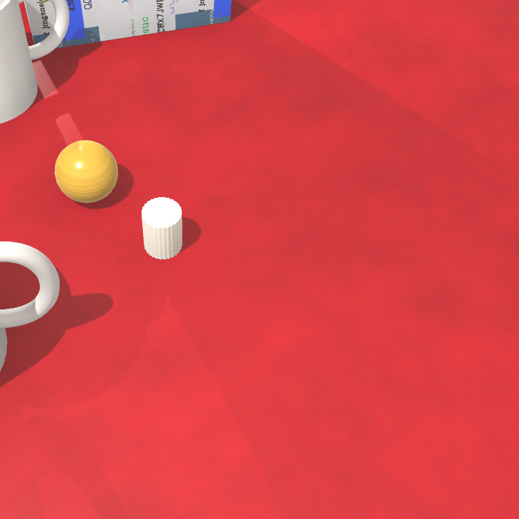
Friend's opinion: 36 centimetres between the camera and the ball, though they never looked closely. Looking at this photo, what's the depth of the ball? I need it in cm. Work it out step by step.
True size ≈ 3.8 cm
Opposite edges: (55, 171), (117, 171)
Apparent size = 117 − 55 = 62 px
Focal length ≈ 670 px
Depth = focal length × true size / apparent size = 670 × 3.8 / 62 = 41.1 cm
